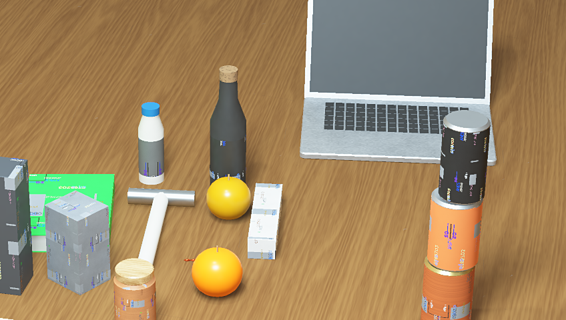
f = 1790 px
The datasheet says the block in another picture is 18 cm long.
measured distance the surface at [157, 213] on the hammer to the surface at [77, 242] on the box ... 25 cm
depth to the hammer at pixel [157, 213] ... 288 cm
